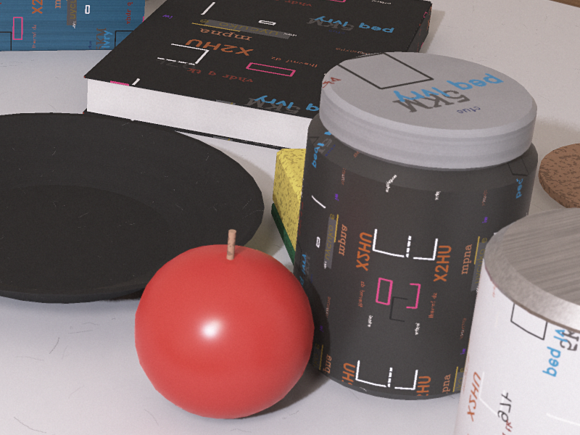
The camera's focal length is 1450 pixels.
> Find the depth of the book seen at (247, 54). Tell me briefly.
Looks like 0.762 metres.
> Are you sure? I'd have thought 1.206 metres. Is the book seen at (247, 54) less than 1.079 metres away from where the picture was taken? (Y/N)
Y
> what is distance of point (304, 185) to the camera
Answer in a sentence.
It's roughly 0.514 metres from the lens.
